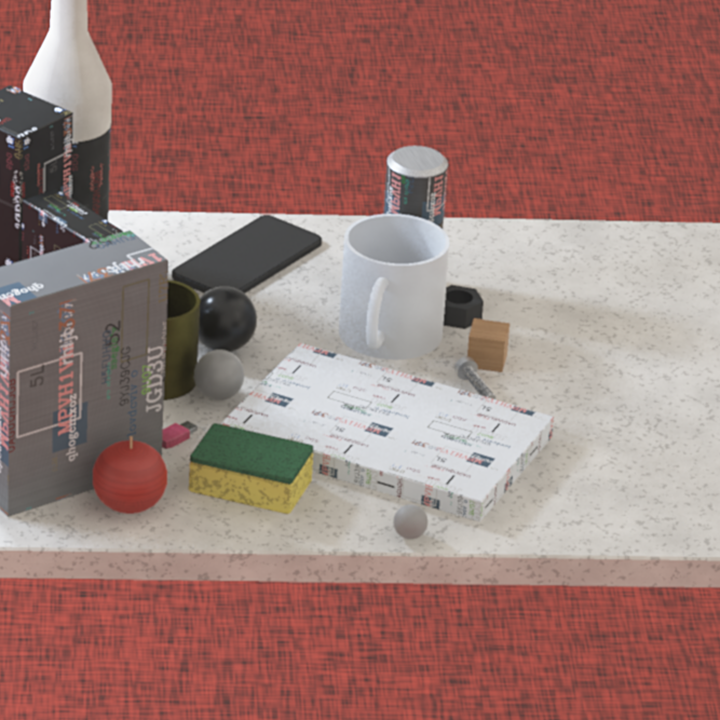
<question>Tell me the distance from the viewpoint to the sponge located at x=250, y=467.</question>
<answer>3.24 metres</answer>
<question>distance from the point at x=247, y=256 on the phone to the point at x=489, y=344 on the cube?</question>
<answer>0.27 metres</answer>
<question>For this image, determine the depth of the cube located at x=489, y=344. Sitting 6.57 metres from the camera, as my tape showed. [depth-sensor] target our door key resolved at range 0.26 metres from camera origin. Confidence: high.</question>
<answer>6.57 metres</answer>
